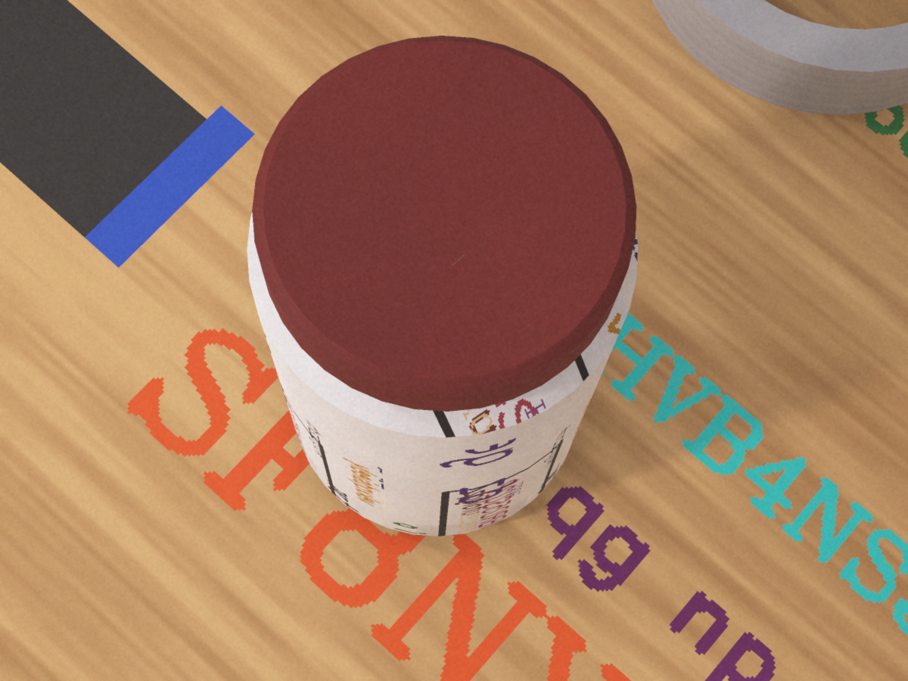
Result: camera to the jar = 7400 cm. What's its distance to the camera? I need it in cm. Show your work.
7400 cm can't be right, so I'll go by the picture.
Real span ≈ 6.6 cm
Opposite edges: (253, 293), (635, 278)
Span in pixels = √((635 - 253)² + (293 - 278)²) = 382 px
Focal length ≈ 1530 px
Depth = focal length × real span / span in pixels = 1530 × 6.6 / 382 = 26.4 cm
